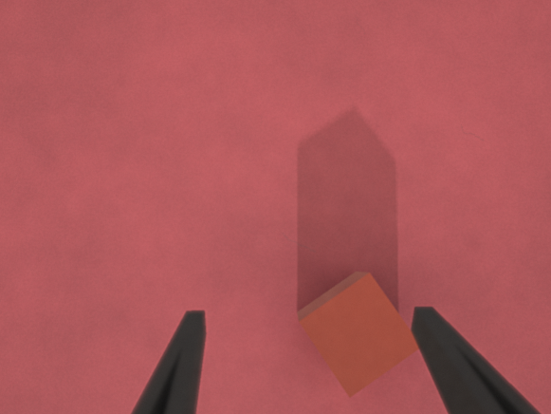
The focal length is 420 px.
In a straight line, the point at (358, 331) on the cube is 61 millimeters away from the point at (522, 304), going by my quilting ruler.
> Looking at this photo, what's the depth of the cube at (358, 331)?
approximately 115 millimeters
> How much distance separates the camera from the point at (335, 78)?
approximately 149 millimeters
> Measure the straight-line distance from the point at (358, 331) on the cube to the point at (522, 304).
61 millimeters
